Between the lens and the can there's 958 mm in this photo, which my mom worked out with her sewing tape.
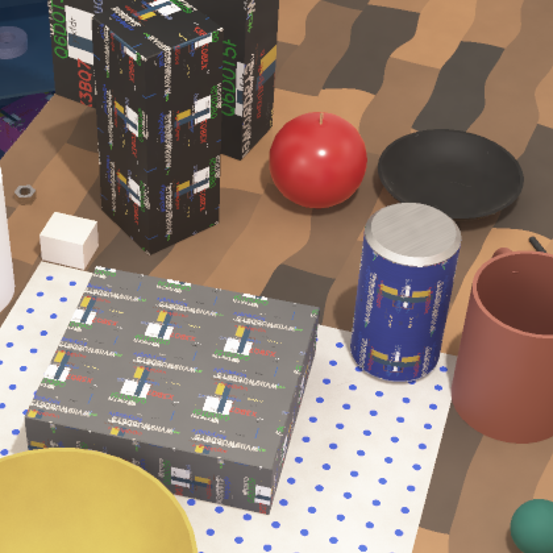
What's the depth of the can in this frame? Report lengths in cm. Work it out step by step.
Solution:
Depth ≈ 95.8 cm (given)
There's nothing to calculate: the depth is 95.8 cm.
